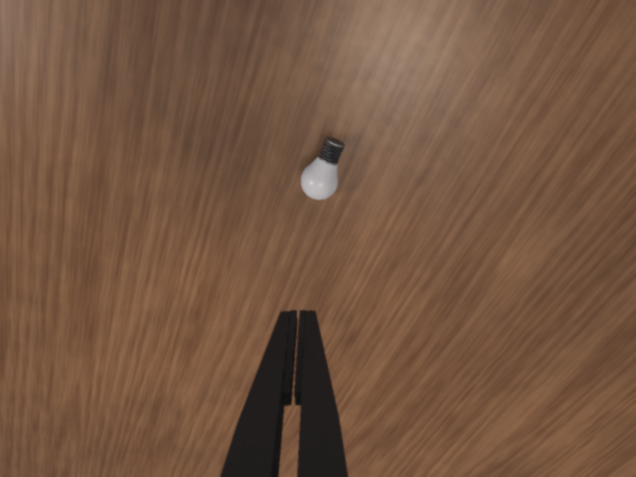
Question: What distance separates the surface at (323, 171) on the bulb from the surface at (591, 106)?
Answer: It comes to 15.4 cm.

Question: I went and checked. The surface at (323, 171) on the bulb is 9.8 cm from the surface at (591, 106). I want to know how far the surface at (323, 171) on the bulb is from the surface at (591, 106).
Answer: It comes to 9.8 cm.

